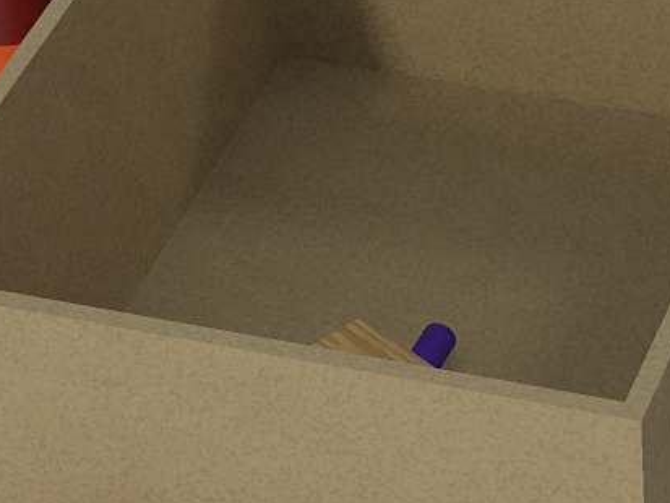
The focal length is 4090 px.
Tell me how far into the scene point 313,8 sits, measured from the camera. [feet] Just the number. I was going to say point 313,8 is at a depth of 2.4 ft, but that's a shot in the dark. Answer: 6.1
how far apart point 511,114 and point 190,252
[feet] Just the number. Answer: 0.5
